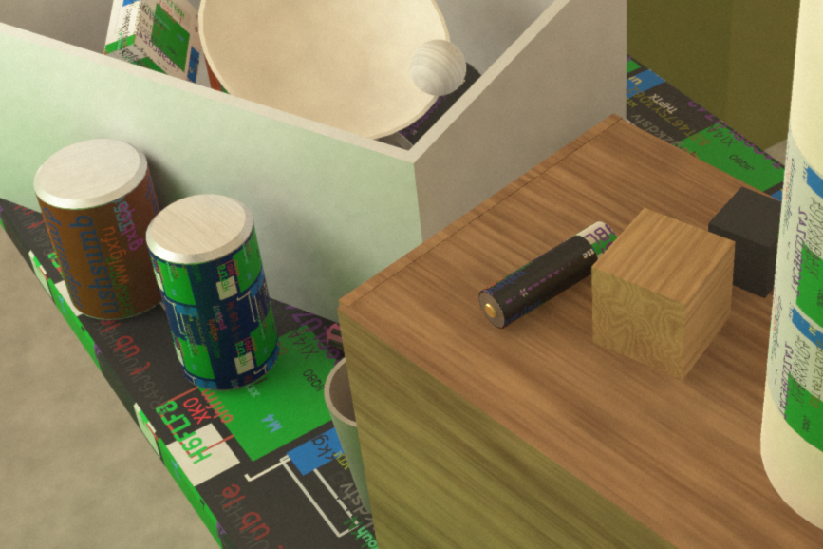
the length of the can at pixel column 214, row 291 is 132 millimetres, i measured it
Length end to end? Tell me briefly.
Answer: It's 132 millimetres long.
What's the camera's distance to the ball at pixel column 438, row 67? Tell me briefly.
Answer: The depth is 997 millimetres.
